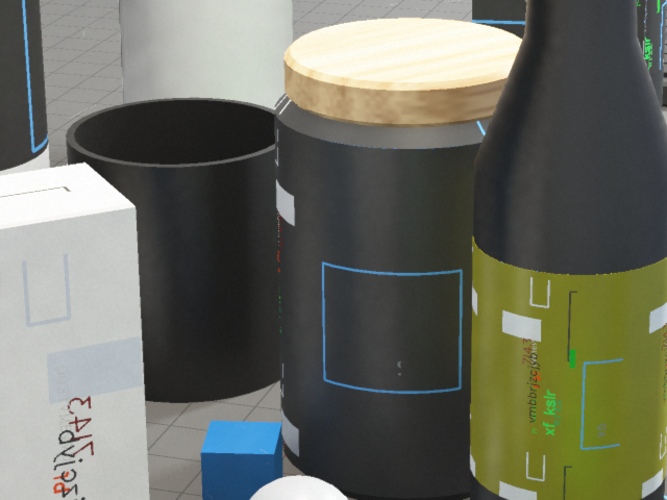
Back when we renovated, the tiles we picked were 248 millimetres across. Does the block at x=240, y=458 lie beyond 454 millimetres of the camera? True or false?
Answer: True
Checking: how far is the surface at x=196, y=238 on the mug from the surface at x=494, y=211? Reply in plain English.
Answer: 191 millimetres or so.
